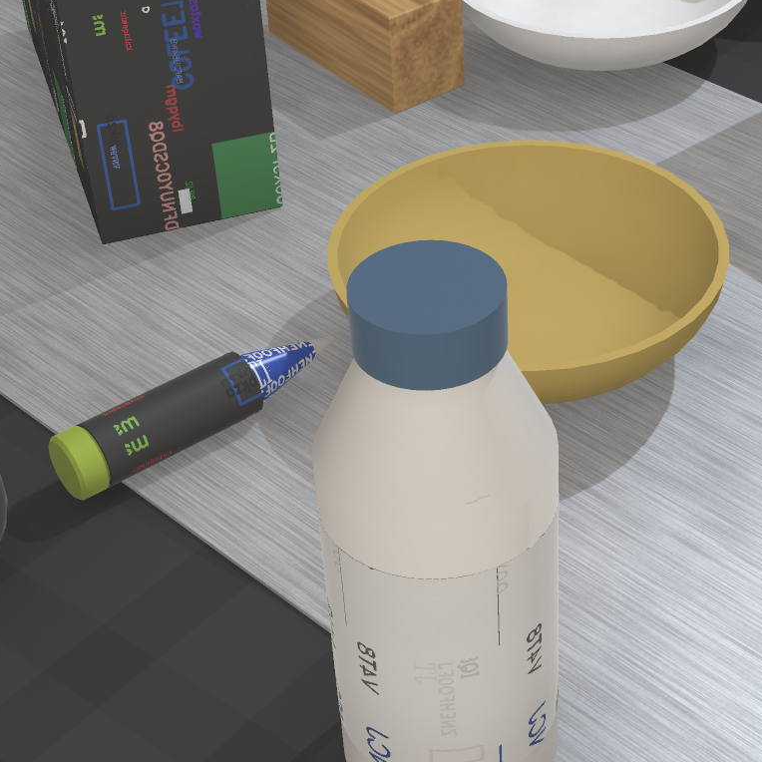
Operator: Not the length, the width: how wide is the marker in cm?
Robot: Approximately 1.8cm
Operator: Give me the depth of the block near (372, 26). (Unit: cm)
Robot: Approximately 62.4cm
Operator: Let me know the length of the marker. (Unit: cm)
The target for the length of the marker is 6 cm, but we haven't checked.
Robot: Approximately 8.7cm
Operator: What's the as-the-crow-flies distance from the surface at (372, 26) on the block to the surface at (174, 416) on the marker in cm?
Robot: Approximately 19.5cm
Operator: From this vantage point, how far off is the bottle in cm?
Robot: Approximately 34.2cm
